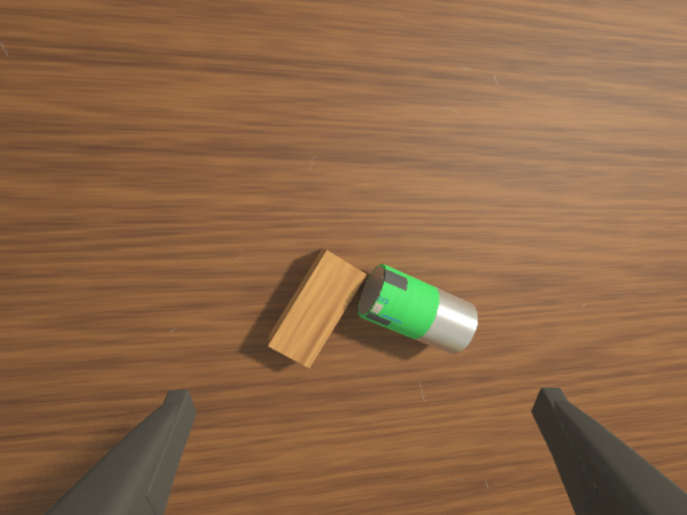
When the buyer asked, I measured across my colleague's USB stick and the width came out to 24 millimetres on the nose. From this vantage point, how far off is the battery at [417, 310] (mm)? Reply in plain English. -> The camera is 210 millimeters from the battery at [417, 310].
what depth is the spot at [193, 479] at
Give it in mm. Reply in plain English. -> About 228 millimeters from the camera.
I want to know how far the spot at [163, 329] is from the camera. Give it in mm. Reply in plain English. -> It's 218 millimeters away.
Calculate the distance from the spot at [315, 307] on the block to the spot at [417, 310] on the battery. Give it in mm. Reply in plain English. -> Straight line: 56 millimeters.
